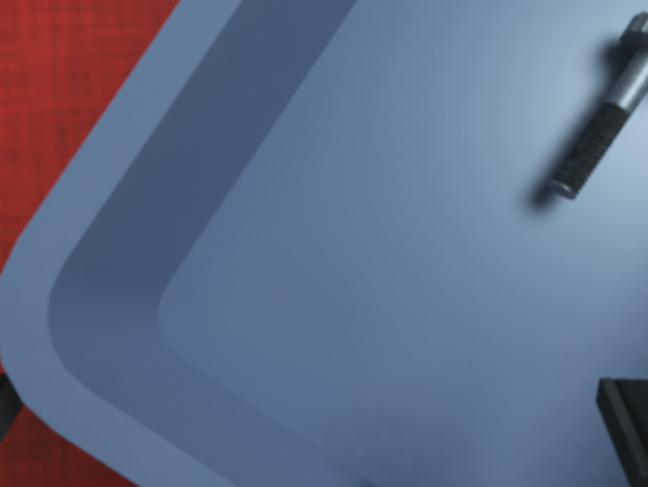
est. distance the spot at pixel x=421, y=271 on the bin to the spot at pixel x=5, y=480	11.8 centimetres
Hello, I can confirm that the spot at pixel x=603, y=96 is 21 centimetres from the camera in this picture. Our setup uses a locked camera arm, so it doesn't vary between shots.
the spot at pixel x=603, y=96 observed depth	21 centimetres
